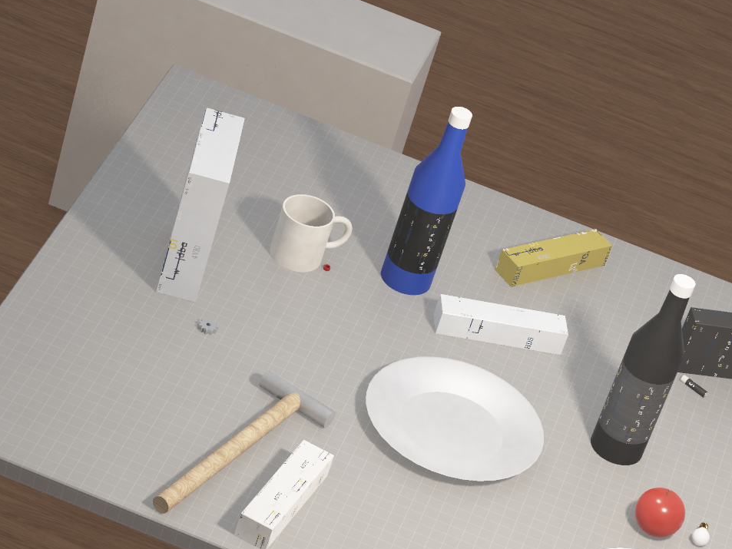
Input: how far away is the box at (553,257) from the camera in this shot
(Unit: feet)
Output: 14.1
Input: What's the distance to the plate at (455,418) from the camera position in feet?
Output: 13.1
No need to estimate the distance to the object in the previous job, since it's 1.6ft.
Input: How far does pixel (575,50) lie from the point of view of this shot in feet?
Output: 21.6
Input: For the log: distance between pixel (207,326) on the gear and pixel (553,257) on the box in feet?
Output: 1.9
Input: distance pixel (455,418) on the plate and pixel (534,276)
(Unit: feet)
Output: 1.3
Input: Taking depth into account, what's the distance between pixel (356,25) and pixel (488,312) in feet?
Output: 4.3
